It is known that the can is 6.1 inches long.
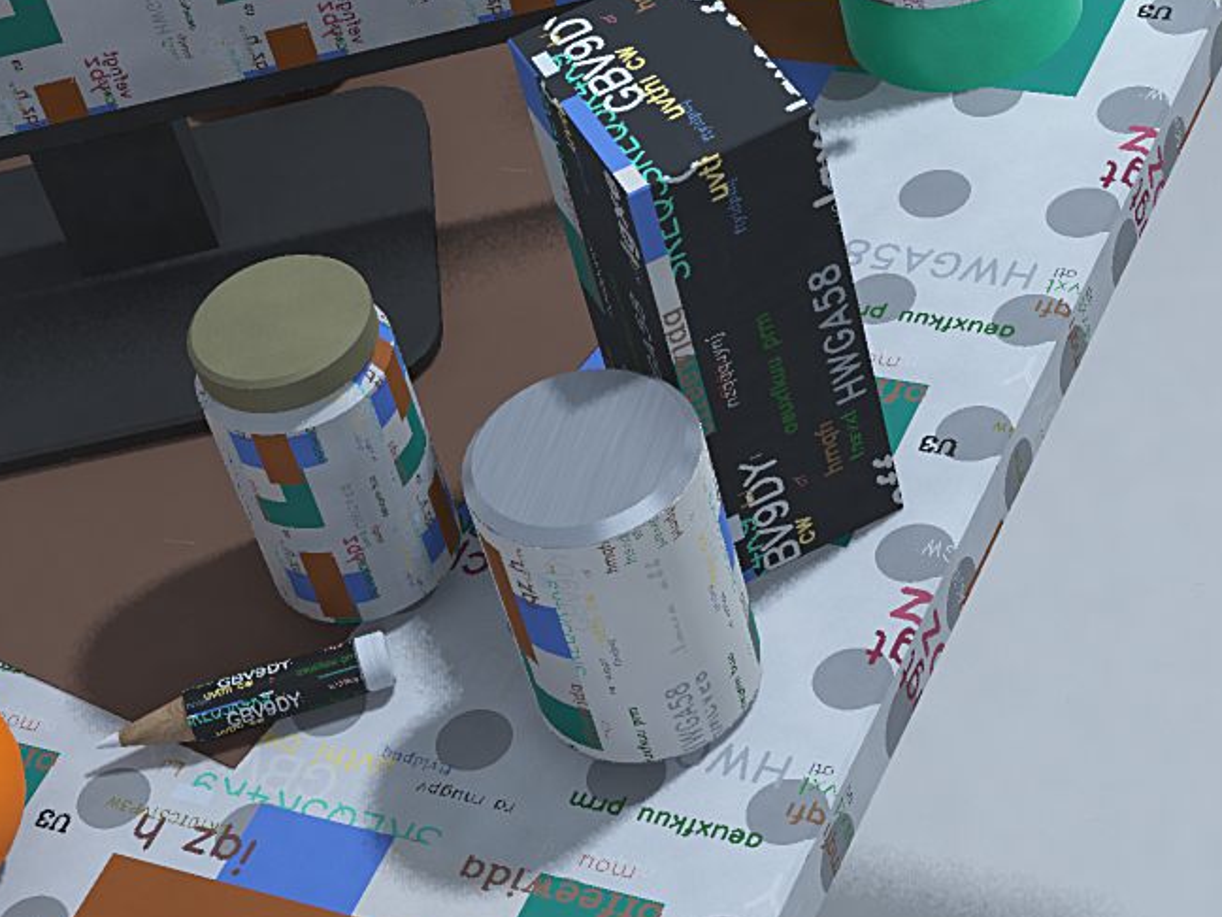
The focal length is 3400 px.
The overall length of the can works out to 6.1 inches.
